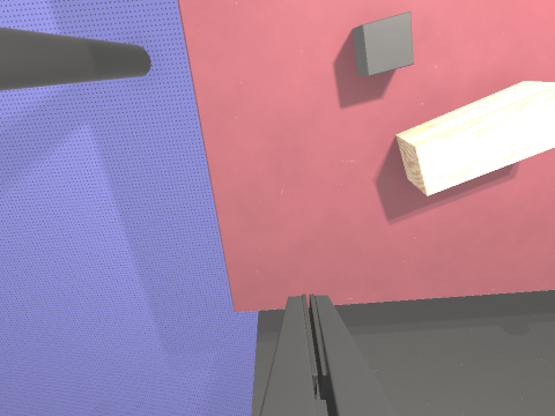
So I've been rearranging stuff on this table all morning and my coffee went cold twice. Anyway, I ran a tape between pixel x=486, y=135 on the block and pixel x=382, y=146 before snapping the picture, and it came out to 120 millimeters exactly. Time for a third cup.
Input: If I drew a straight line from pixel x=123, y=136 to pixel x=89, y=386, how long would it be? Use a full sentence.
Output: The segment joining pixel x=123, y=136 and pixel x=89, y=386 has a length of 1625 millimeters.
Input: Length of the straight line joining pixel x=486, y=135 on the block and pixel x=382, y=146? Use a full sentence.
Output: Between pixel x=486, y=135 on the block and pixel x=382, y=146, the distance is 120 millimeters.
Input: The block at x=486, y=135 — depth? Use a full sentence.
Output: The block at x=486, y=135 is at a depth of 373 millimeters.
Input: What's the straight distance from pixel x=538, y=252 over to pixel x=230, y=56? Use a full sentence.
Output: Taking depth into account, pixel x=538, y=252 and pixel x=230, y=56 are 546 millimeters apart.
